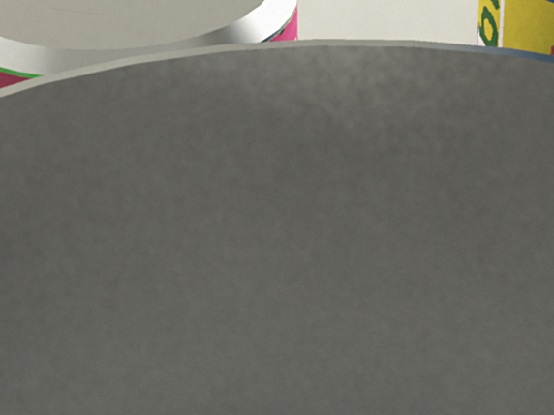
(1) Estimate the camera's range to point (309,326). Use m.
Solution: 0.353 m
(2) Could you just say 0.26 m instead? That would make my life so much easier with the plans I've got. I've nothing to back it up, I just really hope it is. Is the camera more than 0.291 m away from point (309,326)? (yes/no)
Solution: Yes
